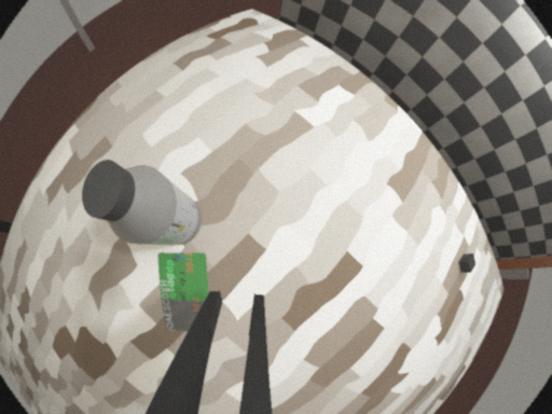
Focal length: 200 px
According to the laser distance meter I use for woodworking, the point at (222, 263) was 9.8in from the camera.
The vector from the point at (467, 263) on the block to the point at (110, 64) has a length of 126.8in.
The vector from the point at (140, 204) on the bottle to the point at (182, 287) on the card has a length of 6.3in.
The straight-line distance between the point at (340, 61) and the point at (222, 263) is 18.2in.
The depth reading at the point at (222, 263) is 9.8in.
